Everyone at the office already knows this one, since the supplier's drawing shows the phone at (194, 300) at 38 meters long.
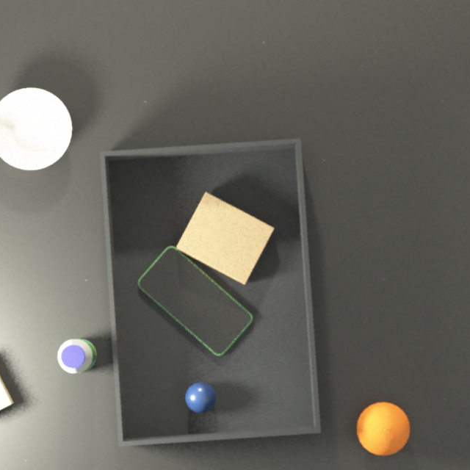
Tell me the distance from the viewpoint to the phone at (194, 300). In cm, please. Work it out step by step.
38 meters can't be right, so I'll go by the picture.
True size ≈ 14.8 cm
Opposite edges: (153, 264), (237, 338)
Size in the image = sqrt((237 - 153)^2 + (338 - 264)^2) = 112 px
Focal length ≈ 2100 px
Depth = focal length * true size / size in the image = 2100 * 14.8 / 112 = 277.5 cm
